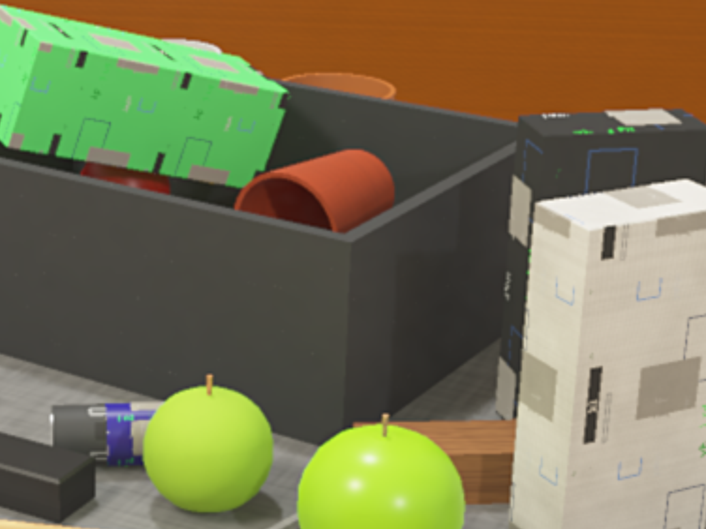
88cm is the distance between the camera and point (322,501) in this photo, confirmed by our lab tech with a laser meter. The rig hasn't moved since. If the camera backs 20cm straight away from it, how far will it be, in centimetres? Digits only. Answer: 108
